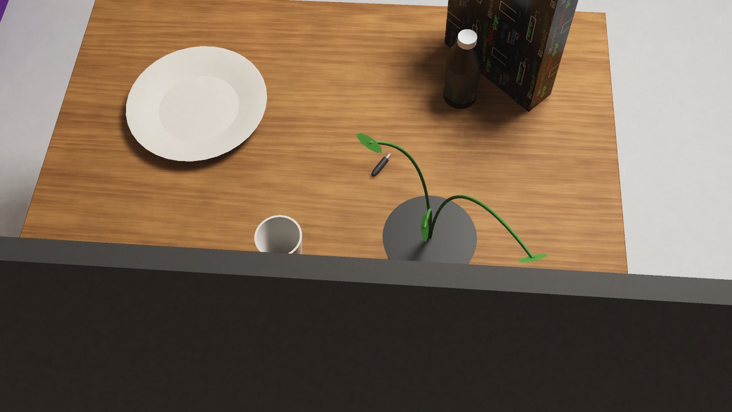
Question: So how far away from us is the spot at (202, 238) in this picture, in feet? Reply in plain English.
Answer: Somewhere near 4.1 feet.

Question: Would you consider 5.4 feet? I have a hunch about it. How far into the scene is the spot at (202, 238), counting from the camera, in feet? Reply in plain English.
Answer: Close to 4.1 feet.

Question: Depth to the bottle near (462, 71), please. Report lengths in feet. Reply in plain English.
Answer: Roughly 4.1 feet.

